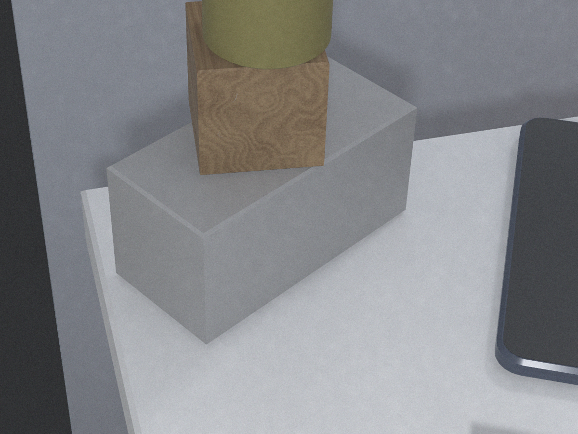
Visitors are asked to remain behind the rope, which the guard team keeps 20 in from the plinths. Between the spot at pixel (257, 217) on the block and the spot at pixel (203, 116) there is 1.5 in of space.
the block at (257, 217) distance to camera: 16.1 in
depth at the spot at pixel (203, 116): 15.7 in
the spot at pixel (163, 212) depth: 15.9 in
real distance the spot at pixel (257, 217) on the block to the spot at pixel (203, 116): 1.5 in
